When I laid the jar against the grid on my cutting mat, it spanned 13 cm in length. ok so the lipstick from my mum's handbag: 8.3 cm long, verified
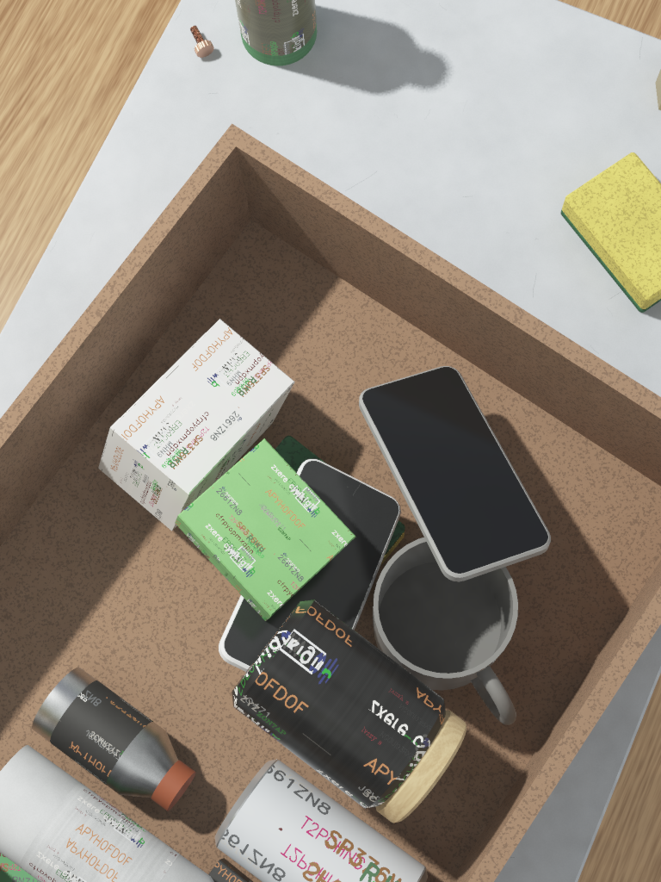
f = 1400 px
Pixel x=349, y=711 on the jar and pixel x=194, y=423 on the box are 23 cm apart.
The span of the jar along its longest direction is 13 cm.
